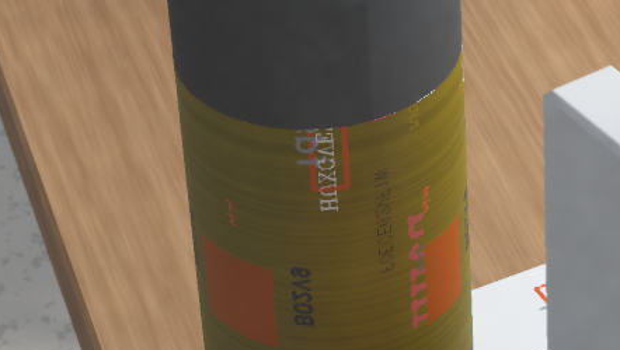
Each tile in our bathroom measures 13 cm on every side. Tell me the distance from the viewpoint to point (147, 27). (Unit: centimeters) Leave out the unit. 103.3
